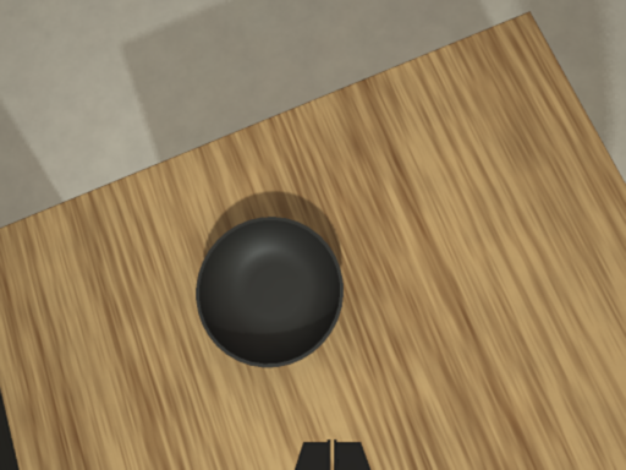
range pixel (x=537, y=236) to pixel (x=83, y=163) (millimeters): 1307
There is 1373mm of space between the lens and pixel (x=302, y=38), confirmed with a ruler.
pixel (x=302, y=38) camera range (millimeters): 1373
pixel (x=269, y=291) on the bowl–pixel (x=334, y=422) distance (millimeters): 127
